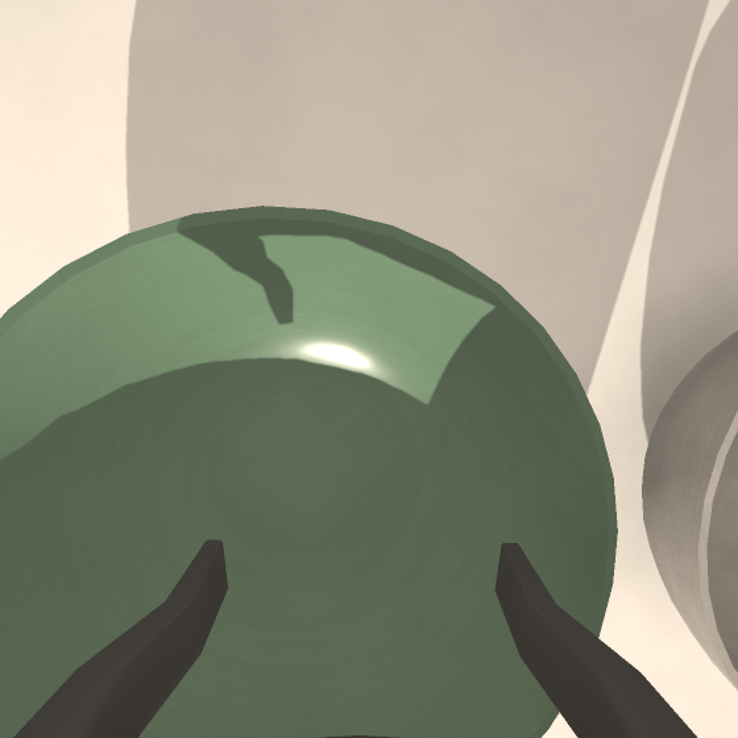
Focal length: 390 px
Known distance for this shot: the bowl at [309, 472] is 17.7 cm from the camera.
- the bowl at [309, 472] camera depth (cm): 17.7
